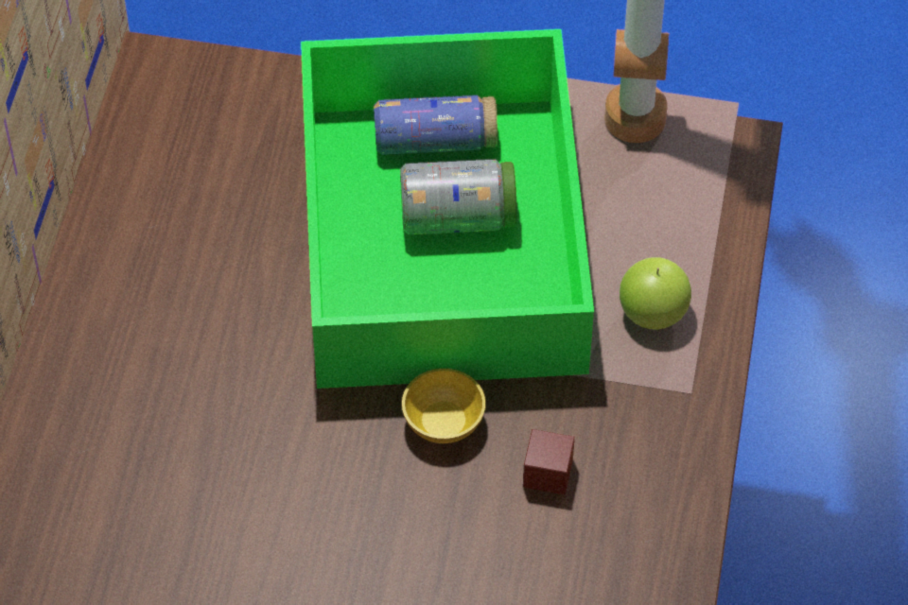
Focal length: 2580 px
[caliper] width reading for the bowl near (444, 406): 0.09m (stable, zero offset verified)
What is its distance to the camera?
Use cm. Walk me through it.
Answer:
Physical size ≈ 9.0 cm (given)
Edge pixels: (402, 406), (484, 406)
Size in pixels = 484 − 402 = 82 px
Distance from the camera = focal length × physical size ÷ size in pixels = 2580 × 9.0 ÷ 82 = 283.2 cm
